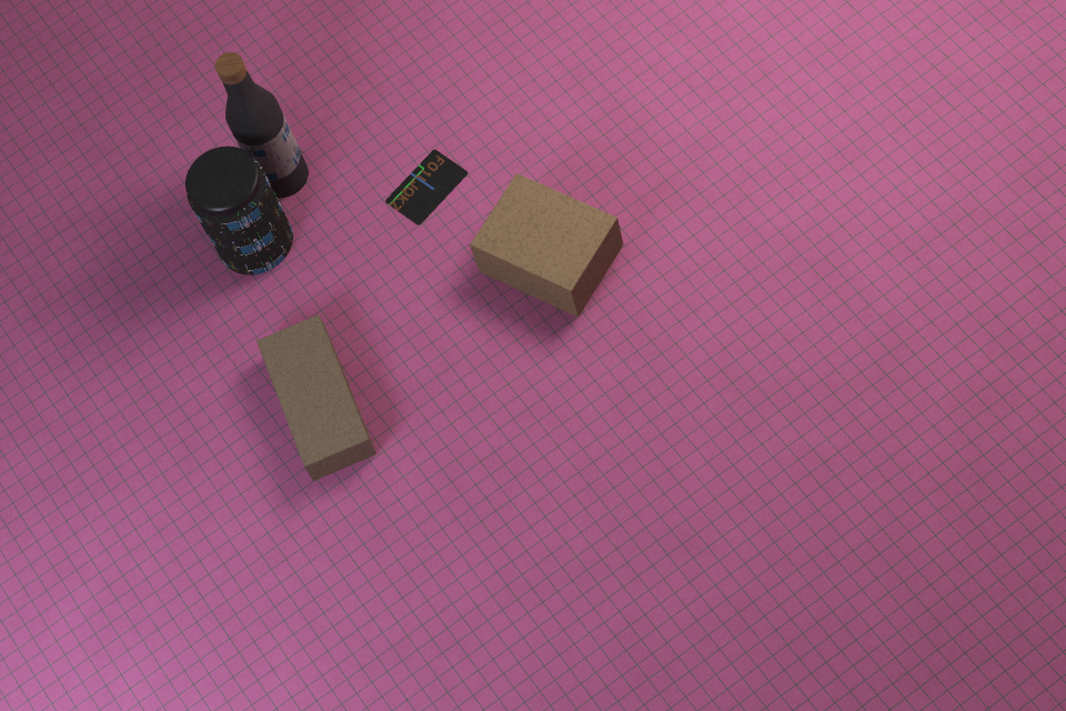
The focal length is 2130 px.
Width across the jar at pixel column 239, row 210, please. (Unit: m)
0.08 m
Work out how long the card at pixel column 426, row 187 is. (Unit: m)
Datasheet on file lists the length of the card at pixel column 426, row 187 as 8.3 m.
That 8.3 m doesn't fit this picture. I'd estimate 0.08 m.
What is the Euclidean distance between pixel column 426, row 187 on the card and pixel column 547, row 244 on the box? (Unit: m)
0.2 m
